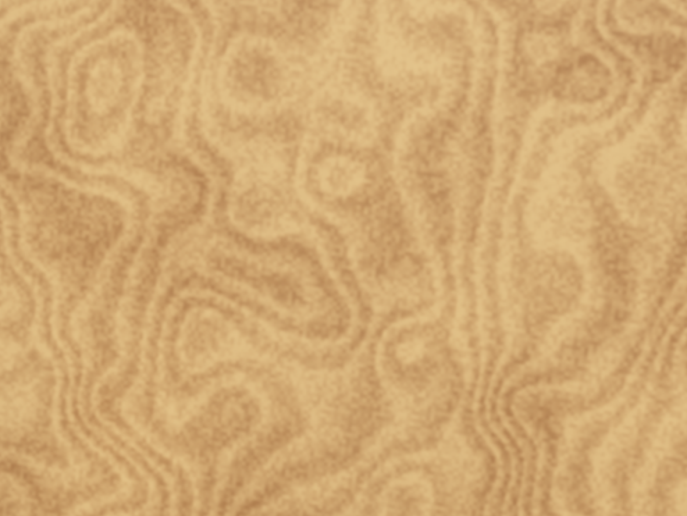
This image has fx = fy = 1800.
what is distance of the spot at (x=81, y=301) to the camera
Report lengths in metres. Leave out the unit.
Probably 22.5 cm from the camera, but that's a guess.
0.215
